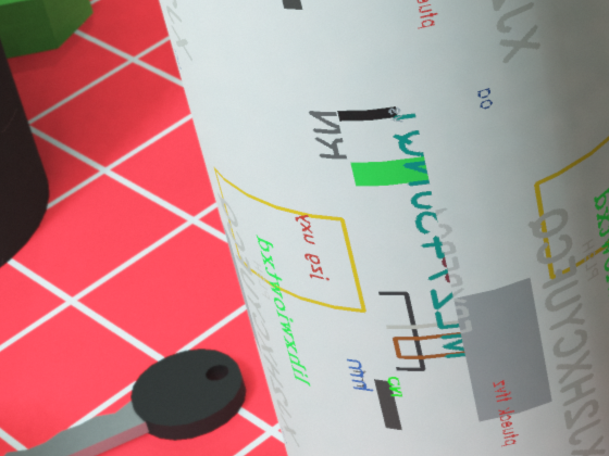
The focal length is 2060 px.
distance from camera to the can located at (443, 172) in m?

0.213 meters

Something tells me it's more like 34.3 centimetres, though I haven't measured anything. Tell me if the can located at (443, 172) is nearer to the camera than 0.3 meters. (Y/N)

Y

